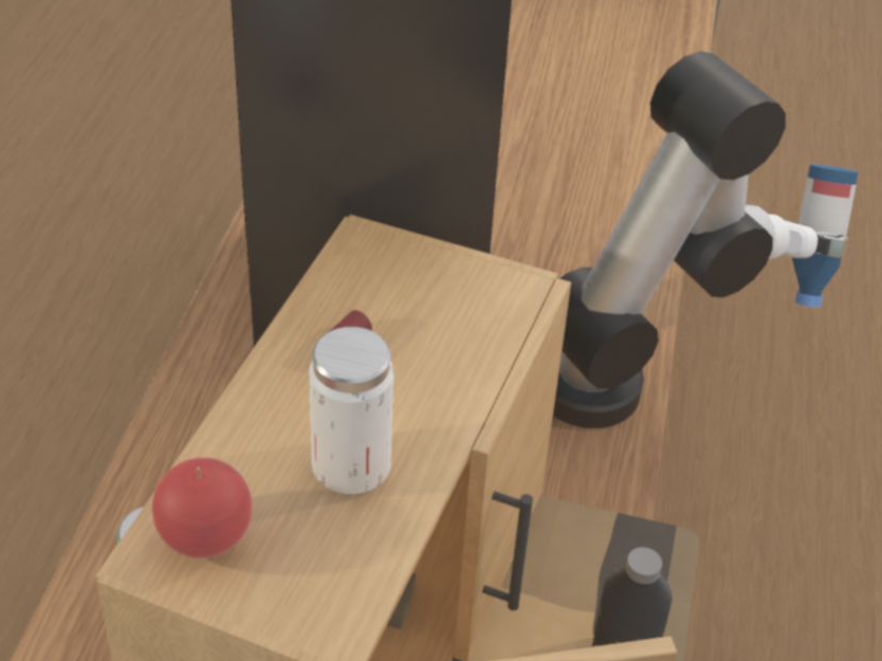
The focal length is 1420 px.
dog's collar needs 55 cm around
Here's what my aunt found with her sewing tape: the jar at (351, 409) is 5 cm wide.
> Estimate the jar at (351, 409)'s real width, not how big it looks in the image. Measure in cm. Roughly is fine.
From what you told me, 5 cm.
